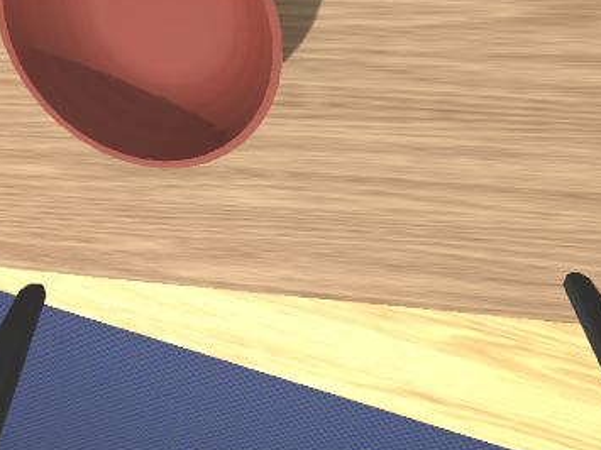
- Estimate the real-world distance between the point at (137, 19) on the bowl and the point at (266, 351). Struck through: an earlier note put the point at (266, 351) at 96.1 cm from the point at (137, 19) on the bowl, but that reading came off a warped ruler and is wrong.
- 16.7 cm
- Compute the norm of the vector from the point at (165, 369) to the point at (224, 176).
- 126.2 cm
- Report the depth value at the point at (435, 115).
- 22.9 cm
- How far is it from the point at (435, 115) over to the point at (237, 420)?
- 137.3 cm
